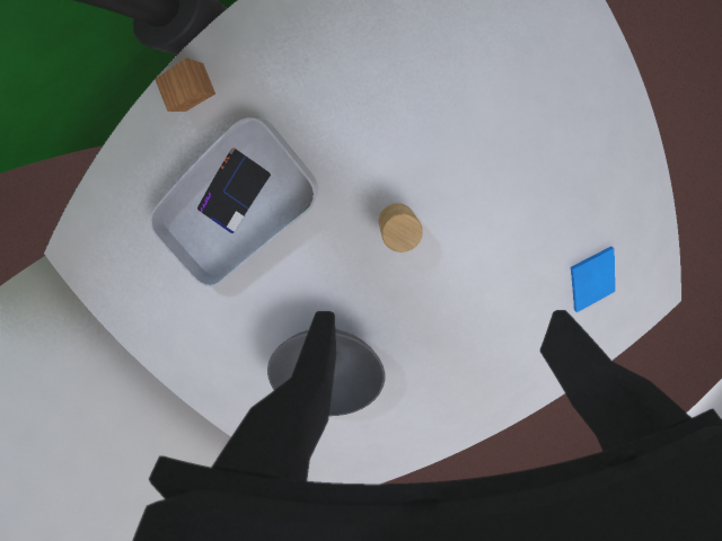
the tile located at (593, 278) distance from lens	16 inches
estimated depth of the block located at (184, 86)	10 inches
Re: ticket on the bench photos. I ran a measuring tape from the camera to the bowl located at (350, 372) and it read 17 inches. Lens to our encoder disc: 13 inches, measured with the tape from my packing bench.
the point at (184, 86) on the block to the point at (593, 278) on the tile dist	21 inches
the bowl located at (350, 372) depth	17 inches
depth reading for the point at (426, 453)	21 inches
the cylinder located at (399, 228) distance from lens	12 inches
